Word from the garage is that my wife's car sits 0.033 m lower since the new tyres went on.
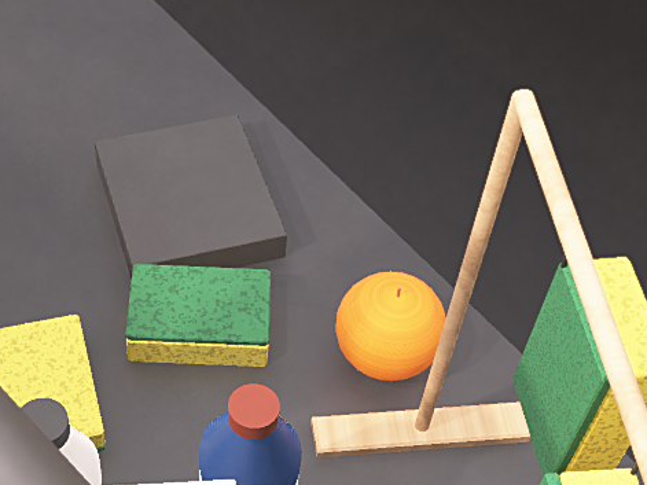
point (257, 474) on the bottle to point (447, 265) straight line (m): 1.31
